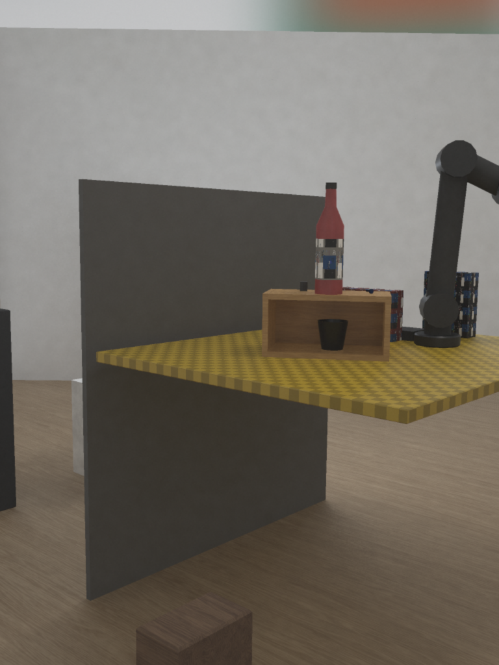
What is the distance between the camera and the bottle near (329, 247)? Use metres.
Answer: Approx. 2.01m.
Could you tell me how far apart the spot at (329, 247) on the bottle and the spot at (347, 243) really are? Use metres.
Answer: Approx. 3.48m.
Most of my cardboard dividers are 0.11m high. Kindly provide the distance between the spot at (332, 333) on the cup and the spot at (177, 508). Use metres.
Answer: Approx. 0.84m.
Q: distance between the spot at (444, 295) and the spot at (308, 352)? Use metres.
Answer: Approx. 0.5m.
